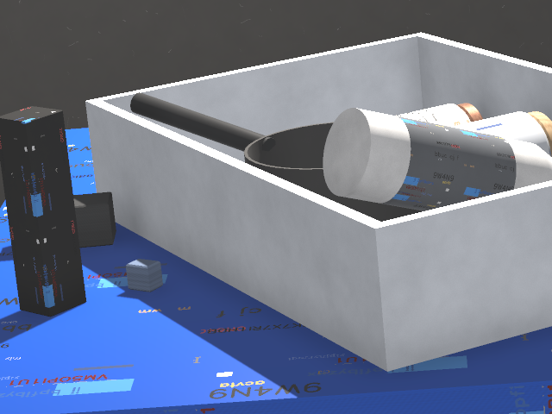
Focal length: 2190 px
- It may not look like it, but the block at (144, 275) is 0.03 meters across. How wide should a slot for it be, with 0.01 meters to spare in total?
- 0.04 meters
